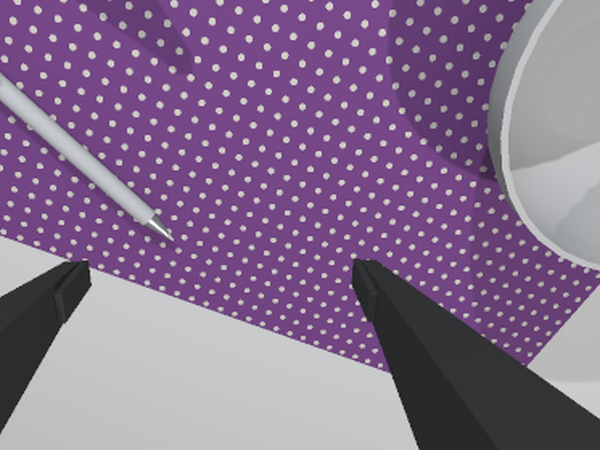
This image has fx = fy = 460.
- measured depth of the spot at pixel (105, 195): 258 mm
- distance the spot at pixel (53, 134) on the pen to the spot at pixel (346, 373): 245 mm
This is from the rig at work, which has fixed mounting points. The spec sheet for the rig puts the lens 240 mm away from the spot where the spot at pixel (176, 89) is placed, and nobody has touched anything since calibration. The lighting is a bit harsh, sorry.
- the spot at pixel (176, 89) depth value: 240 mm
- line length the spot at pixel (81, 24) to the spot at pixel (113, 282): 155 mm
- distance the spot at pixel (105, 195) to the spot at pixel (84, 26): 94 mm
